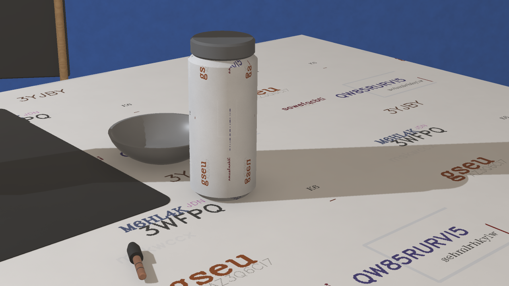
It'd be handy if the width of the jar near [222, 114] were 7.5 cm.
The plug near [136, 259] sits 60.9 cm from the camera.
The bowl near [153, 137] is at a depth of 87 cm.
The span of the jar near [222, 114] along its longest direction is 15.9 cm.
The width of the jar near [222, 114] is 6.2 cm.
